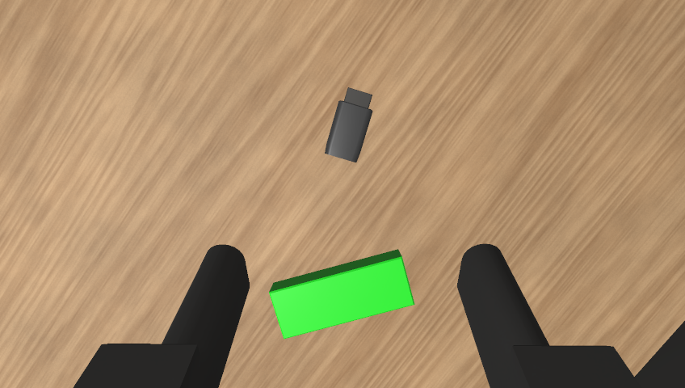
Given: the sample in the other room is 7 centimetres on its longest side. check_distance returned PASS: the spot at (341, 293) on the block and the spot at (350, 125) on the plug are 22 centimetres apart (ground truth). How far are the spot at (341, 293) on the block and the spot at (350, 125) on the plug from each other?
22 centimetres
